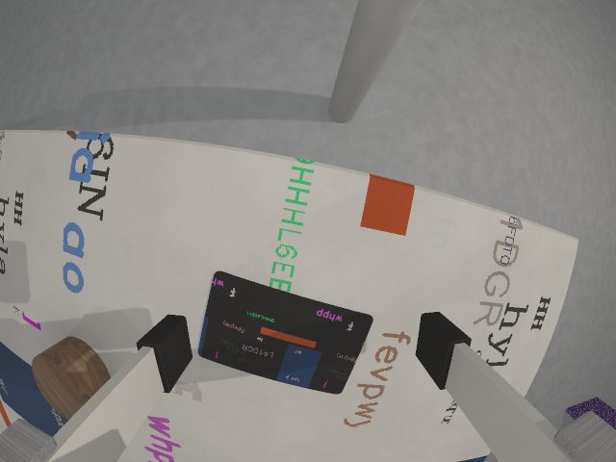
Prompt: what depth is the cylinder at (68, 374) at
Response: about 10.8 centimetres

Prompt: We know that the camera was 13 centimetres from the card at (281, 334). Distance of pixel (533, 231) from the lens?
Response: about 12.9 centimetres

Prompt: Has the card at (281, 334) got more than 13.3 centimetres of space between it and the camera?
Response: no

